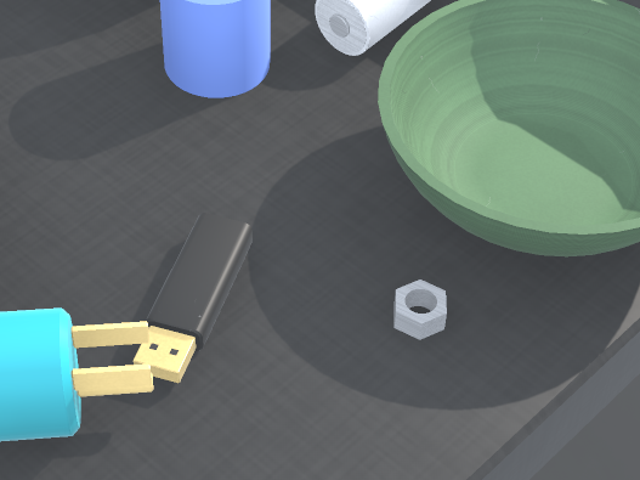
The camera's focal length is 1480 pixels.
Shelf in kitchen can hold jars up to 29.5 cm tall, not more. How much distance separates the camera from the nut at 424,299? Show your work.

Real size: about 1.3 cm
Opposite edges: (394, 309), (446, 309)
Size in pixels = 446 - 394 = 52 px
Distance = focal length * real size / size in pixels = 1480 * 1.3 / 52 = 37.0 cm
